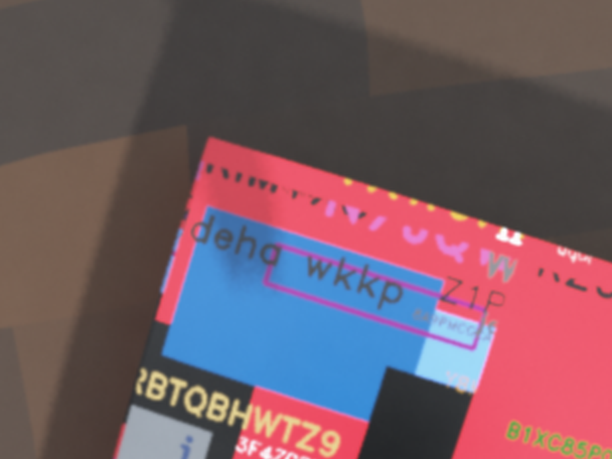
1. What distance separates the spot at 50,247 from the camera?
Around 8.5 inches
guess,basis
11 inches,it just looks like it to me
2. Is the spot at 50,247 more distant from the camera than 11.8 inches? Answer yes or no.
No
